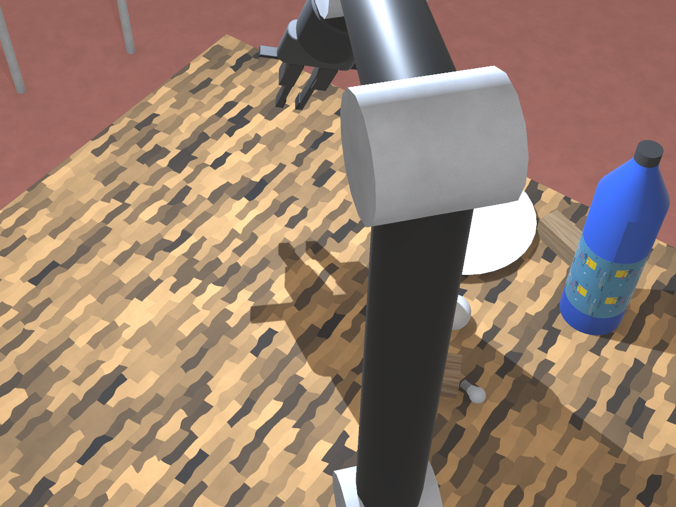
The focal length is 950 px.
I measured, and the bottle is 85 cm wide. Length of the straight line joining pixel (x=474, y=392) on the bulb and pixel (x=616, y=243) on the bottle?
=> My estimate is 260 mm.
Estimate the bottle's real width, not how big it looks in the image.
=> 85 cm can't be right. It looks like about 85 mm.
